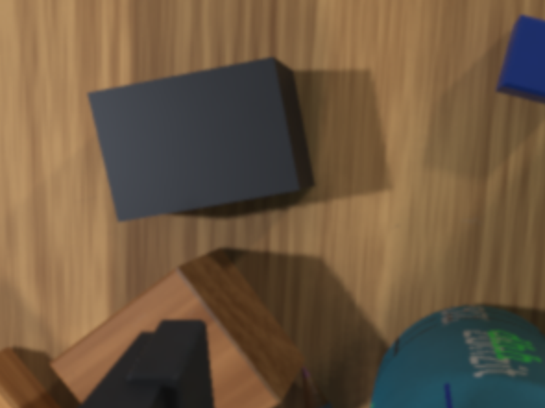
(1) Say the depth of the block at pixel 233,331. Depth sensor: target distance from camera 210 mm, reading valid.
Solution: 210 mm
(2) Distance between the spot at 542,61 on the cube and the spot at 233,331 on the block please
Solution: 116 mm
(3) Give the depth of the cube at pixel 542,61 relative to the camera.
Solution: 210 mm
